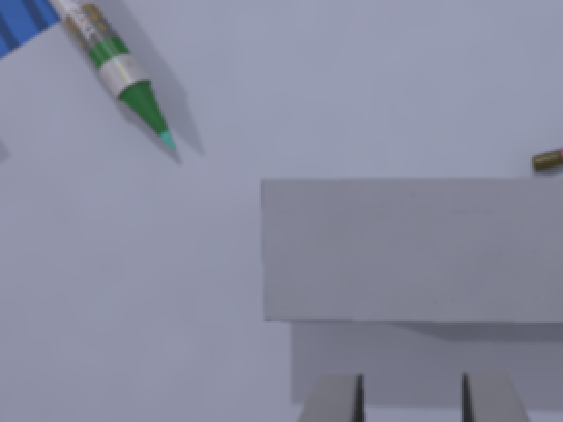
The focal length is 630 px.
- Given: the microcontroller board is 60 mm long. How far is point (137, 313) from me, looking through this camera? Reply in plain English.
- Looks like 317 mm.
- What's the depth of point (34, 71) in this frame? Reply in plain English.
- Roughly 326 mm.
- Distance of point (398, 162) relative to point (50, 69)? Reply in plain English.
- Straight line: 168 mm.
